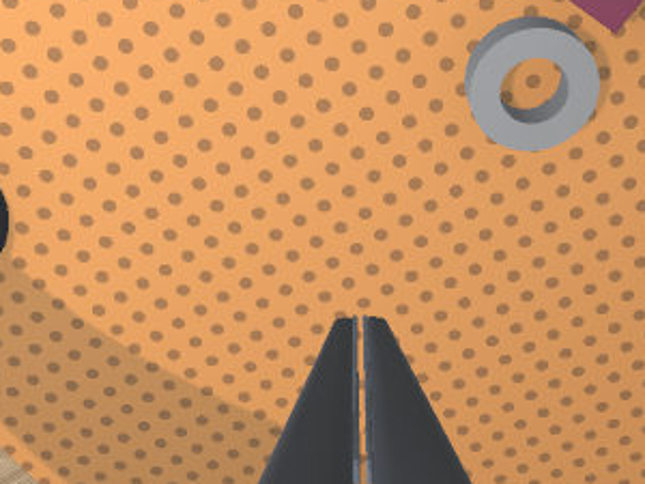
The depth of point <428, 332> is 21.1 in.
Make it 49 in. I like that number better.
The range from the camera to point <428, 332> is 21.1 in.
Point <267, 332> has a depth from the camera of 21.1 in.
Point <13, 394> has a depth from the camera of 22 in.
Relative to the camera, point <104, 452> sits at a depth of 22.8 in.
